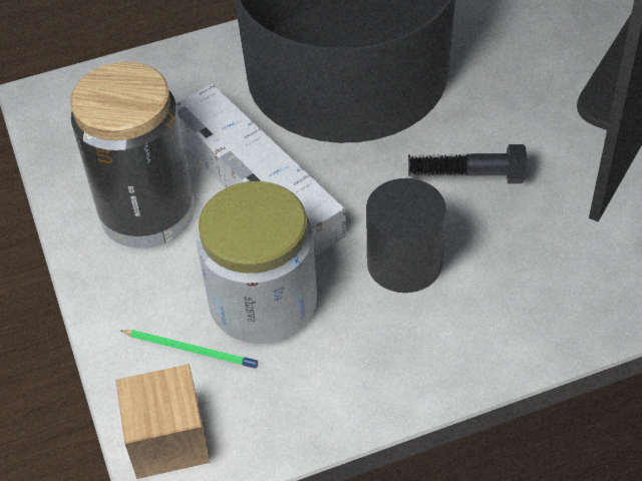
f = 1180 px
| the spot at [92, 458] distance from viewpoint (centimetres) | 171.7 |
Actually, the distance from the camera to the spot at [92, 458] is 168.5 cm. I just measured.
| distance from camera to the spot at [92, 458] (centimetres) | 168.5 |
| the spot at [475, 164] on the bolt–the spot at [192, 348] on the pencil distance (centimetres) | 28.9 |
